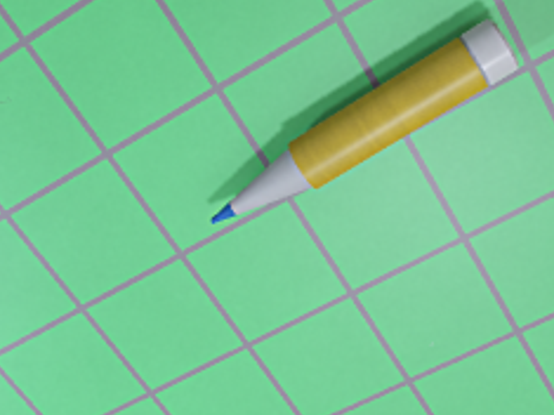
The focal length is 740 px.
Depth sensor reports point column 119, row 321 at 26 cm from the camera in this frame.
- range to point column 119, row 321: 26 cm
